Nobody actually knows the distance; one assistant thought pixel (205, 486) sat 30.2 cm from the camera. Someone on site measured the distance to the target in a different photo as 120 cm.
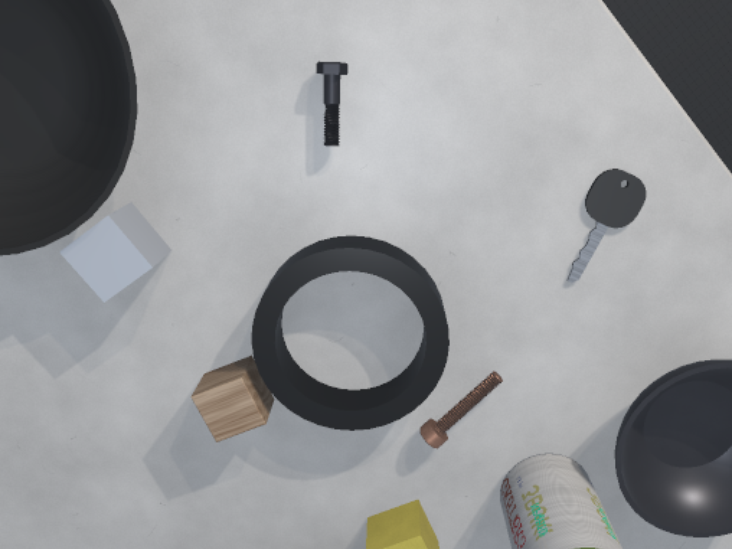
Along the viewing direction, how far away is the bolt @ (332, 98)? about 32.9 cm
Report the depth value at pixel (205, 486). about 40.6 cm
